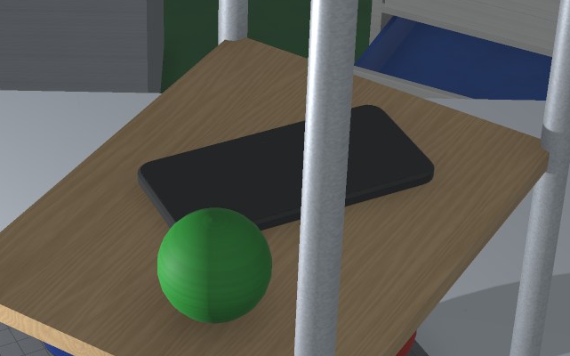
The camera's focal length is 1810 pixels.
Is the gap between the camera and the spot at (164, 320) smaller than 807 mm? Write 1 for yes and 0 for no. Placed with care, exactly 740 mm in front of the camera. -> 1
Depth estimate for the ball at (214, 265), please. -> 710 mm.
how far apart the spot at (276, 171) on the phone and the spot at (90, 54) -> 1199 mm.
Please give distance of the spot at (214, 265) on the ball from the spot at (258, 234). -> 26 mm.
